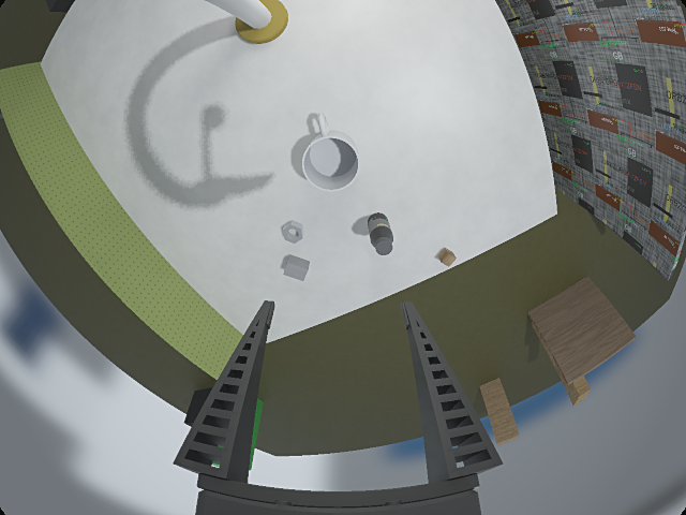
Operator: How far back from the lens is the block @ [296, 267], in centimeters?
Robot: 55.6
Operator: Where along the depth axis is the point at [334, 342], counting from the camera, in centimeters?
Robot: 210.2
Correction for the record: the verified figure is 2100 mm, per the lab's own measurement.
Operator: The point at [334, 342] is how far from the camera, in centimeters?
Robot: 210
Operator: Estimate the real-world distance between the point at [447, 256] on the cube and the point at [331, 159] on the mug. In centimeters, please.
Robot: 31.6
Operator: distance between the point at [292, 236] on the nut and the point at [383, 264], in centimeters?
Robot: 21
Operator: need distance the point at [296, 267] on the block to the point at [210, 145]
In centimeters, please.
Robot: 30.9
